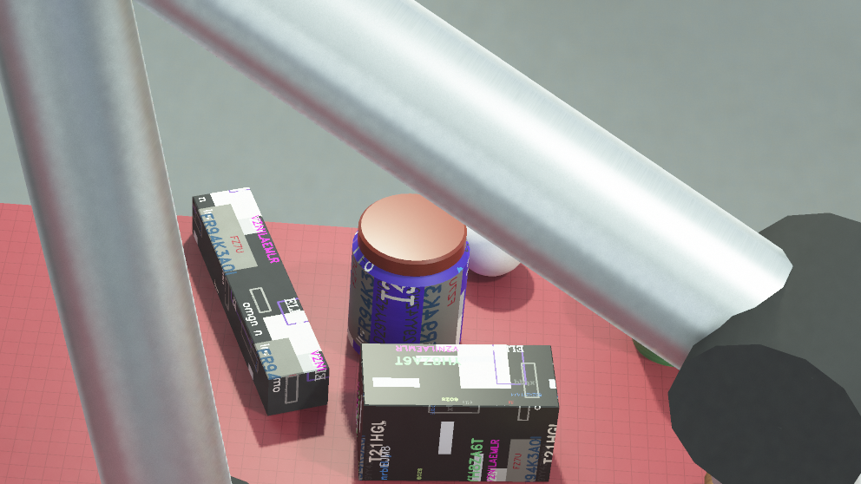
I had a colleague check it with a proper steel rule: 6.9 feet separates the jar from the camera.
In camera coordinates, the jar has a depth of 6.9 feet.
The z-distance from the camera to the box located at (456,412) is 6.7 feet.
